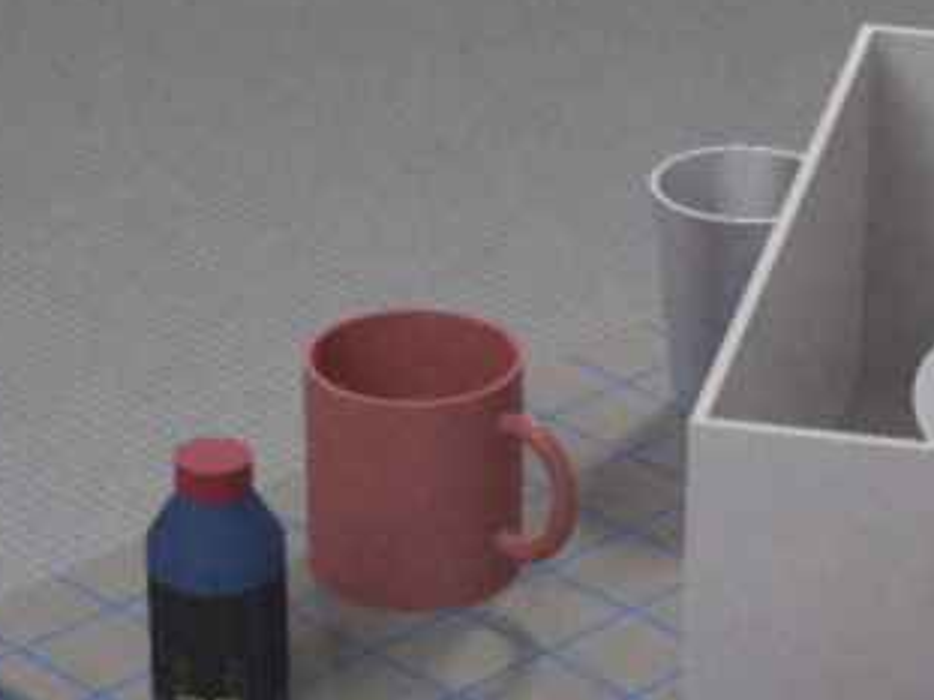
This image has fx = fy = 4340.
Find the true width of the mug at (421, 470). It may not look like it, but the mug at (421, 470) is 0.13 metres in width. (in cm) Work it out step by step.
Real size = 13.0 cm (as stated)
Answer: 13.0 cm
